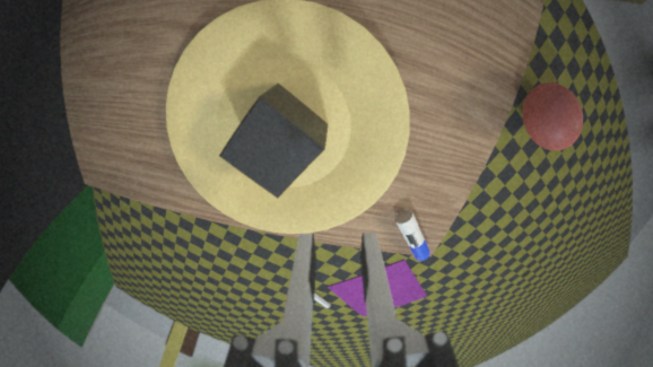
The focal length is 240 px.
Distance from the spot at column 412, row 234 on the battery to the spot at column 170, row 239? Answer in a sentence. The 3D distance between the spot at column 412, row 234 on the battery and the spot at column 170, row 239 comes to 30 cm.
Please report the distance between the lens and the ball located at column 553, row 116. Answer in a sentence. The depth at the ball located at column 553, row 116 is 12 cm.
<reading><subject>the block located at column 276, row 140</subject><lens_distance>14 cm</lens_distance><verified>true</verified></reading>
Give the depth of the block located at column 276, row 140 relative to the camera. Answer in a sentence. The depth of the block located at column 276, row 140 is 14 cm.
